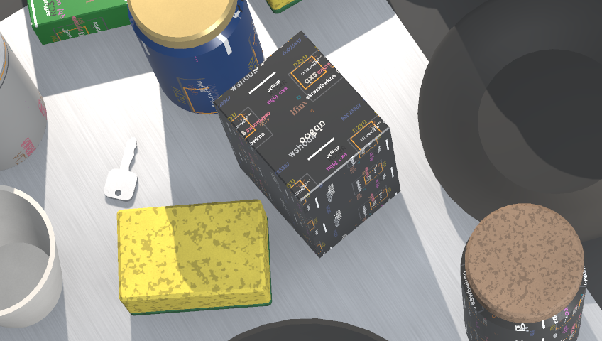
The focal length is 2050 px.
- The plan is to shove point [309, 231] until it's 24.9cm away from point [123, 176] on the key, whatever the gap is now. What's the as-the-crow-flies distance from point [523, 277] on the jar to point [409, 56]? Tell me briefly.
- Looks like 23.8cm.
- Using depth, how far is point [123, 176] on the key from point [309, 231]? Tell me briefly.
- Roughly 14.3cm in a straight line.
